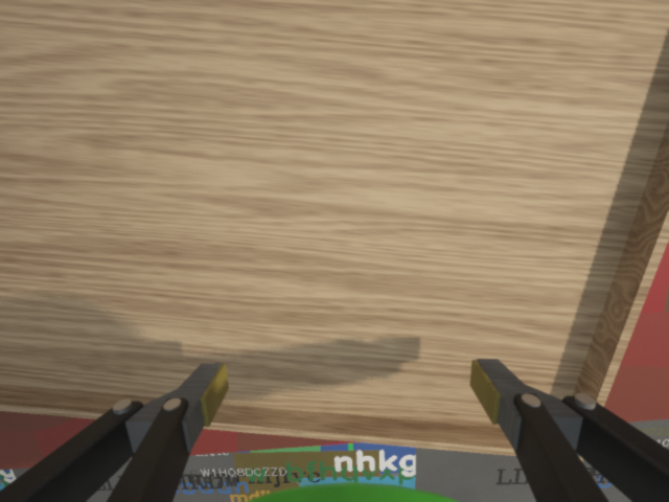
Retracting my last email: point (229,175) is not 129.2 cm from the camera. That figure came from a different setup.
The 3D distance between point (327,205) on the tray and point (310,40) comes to 5.6 cm.
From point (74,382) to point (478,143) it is 20.5 cm.
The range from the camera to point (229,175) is 11.8 cm.
